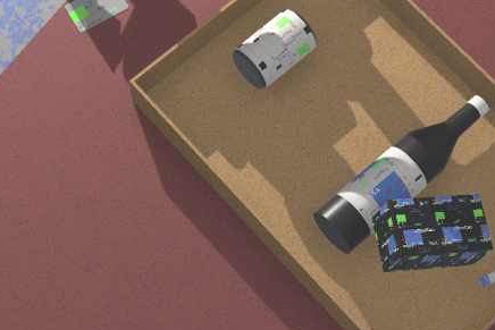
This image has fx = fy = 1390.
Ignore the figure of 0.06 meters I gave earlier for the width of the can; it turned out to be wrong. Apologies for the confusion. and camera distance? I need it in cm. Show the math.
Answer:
True size ≈ 7.2 cm
Edges: (259, 29), (290, 67)
Size in the image = √((290 − 259)² + (67 − 29)²) = 49 px
Distance = focal length × true size / size in the image = 1390 × 7.2 / 49 = 204.2 cm
